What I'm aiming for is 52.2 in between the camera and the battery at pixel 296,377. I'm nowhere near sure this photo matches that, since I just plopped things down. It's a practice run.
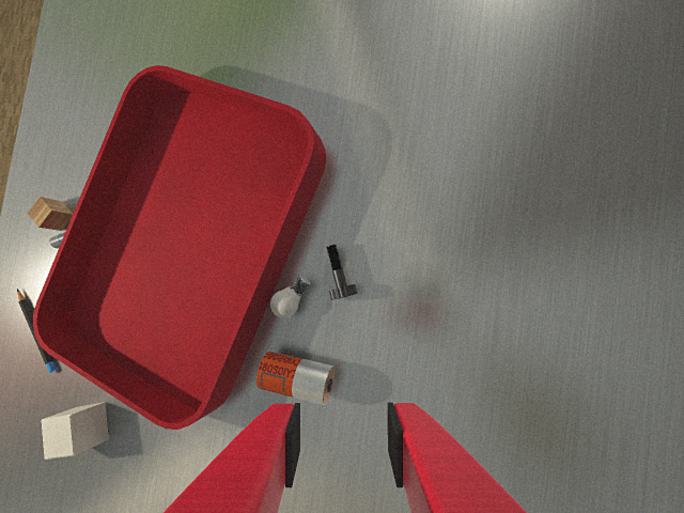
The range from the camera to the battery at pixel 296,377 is 11.2 in.
